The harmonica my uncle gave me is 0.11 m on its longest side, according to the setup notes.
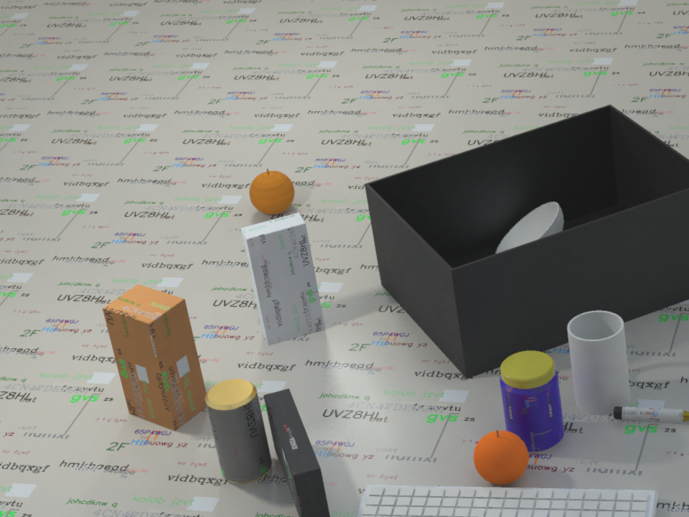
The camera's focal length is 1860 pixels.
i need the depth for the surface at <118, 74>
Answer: 3.6 m
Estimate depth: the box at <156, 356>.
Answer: 2.44 m
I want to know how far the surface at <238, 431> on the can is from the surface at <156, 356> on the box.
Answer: 0.18 m
